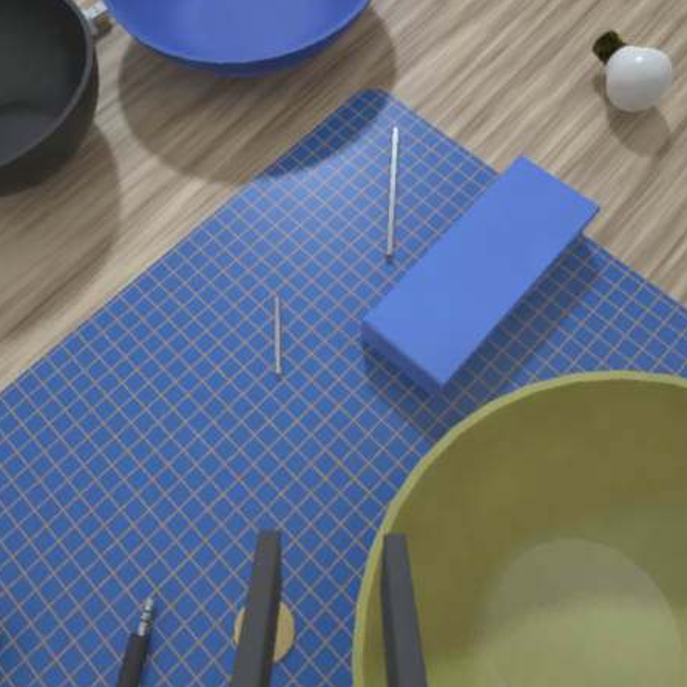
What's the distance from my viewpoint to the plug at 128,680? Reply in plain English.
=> Roughly 21 cm from the viewpoint.
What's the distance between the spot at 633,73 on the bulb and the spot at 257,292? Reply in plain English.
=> They're about 22.2 cm apart.
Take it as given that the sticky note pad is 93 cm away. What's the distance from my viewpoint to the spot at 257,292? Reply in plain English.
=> I'd say 27.3 cm.
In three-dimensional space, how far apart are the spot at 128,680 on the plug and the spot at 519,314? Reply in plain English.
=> It's about 22.9 cm.
